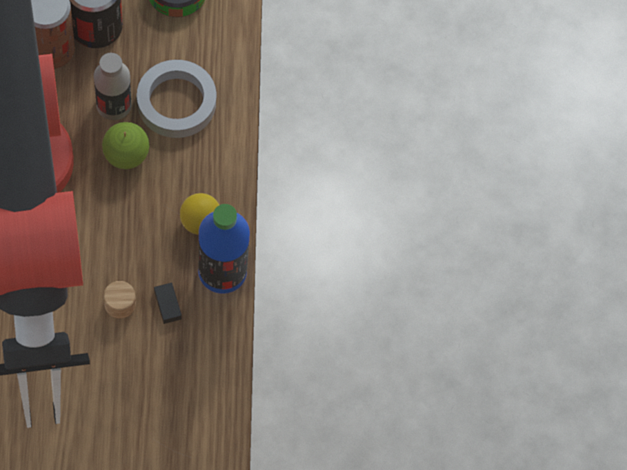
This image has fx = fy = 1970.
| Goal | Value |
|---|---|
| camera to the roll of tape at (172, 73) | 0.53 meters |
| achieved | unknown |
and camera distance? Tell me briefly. Somewhere near 2.74 meters.
